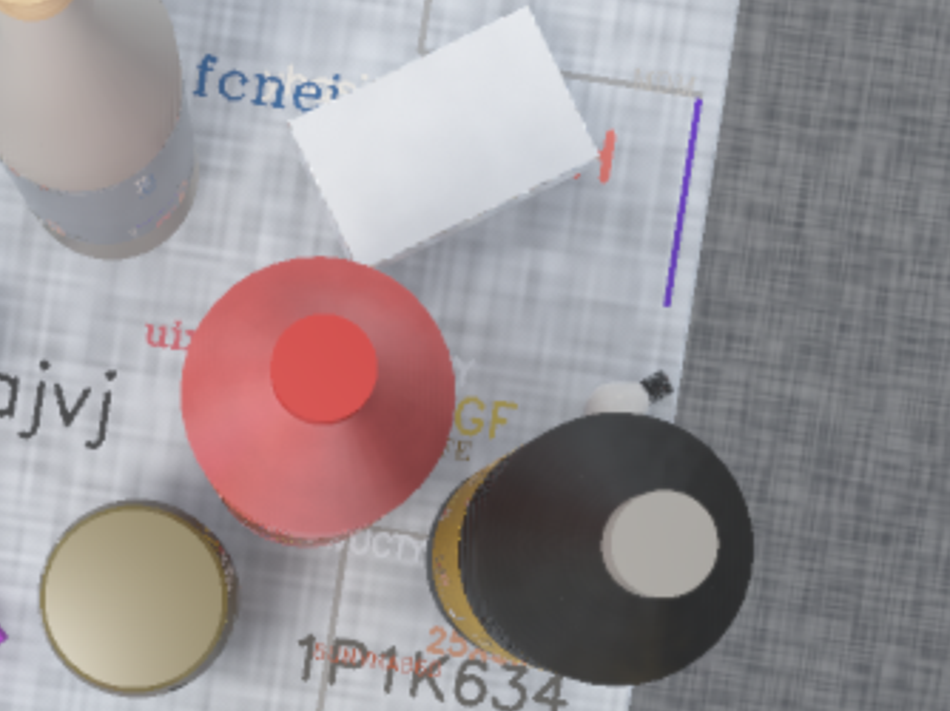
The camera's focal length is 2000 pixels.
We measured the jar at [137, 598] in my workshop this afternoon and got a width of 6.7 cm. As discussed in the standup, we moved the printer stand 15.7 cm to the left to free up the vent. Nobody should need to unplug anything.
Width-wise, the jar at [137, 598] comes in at 6.7 cm.
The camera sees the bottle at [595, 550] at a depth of 52.5 cm.
